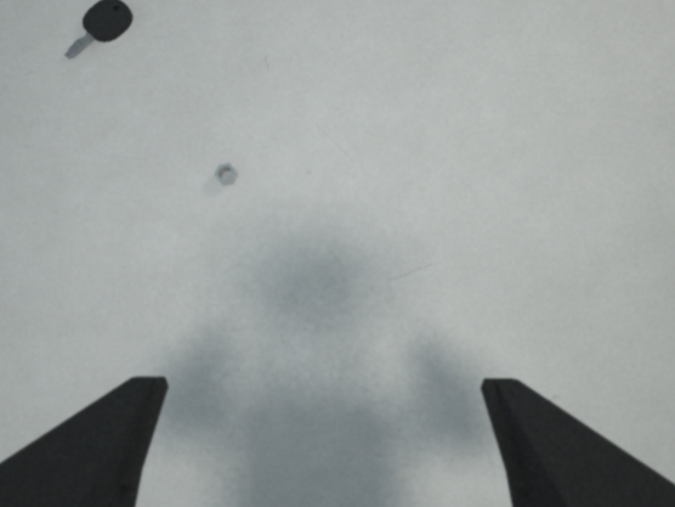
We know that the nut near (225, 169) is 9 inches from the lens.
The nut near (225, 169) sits 9 inches from the camera.
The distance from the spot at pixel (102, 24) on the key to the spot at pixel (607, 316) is 12 inches.
